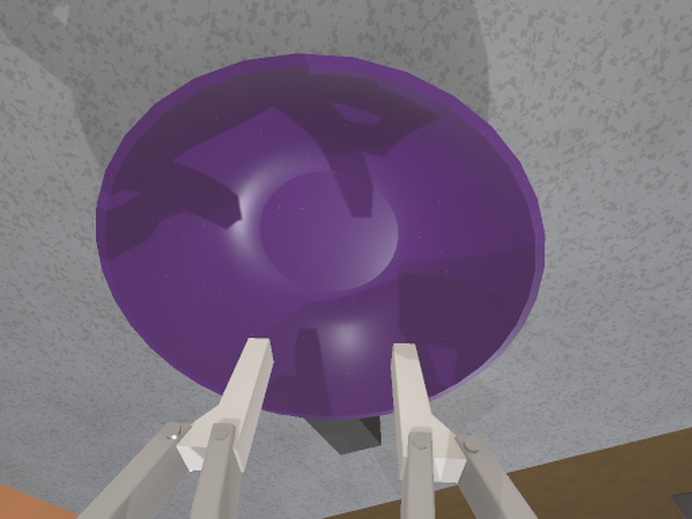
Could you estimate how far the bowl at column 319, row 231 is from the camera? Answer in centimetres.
It's 16.8 centimetres away.
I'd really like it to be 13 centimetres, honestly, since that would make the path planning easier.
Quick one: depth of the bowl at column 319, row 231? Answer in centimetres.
16.8 centimetres.
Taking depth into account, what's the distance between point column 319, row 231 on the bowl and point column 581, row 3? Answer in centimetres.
12.9 centimetres or so.
